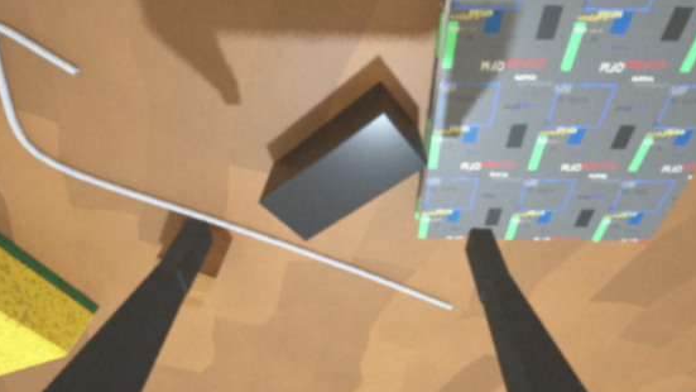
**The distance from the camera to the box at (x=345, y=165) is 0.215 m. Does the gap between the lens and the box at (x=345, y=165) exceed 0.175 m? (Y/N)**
Y

